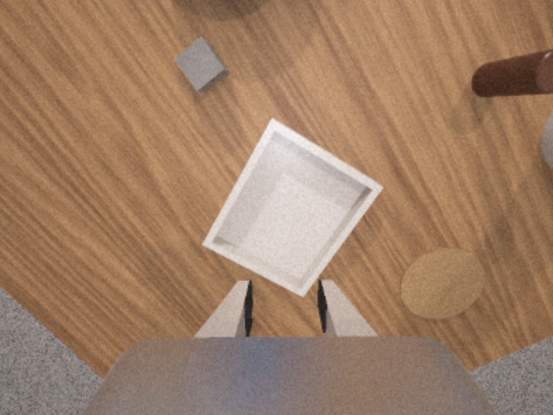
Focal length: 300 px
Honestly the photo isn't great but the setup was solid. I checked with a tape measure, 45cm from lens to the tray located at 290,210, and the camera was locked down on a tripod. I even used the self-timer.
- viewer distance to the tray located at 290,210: 45cm.
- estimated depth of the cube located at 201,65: 36cm.
